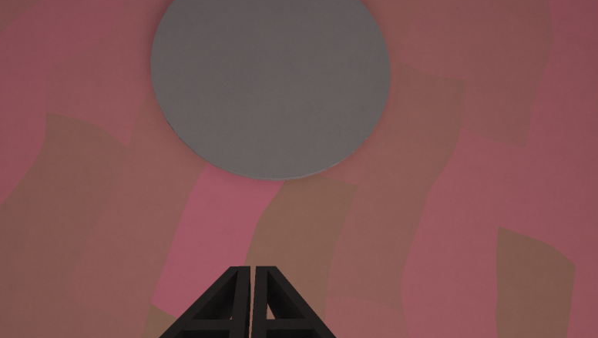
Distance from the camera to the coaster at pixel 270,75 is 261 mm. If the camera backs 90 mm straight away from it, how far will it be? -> 351 mm.
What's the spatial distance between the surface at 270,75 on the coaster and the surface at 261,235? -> 90 mm.
